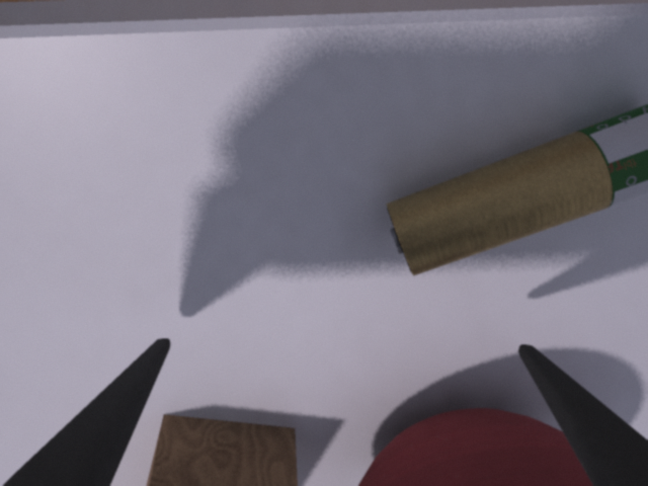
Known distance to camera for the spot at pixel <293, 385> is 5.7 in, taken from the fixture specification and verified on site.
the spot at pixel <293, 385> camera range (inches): 5.7
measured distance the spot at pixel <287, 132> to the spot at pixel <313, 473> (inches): 5.6
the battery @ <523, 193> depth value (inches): 3.5
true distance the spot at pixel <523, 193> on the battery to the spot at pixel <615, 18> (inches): 1.4
